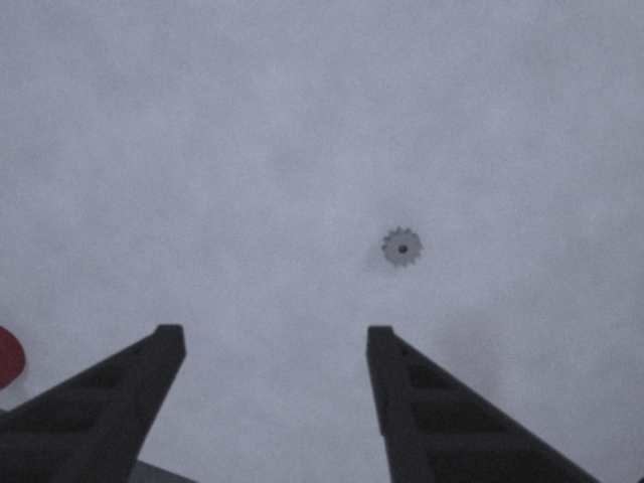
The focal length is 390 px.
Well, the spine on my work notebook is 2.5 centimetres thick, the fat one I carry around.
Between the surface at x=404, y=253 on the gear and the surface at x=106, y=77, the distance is 33.4 centimetres.
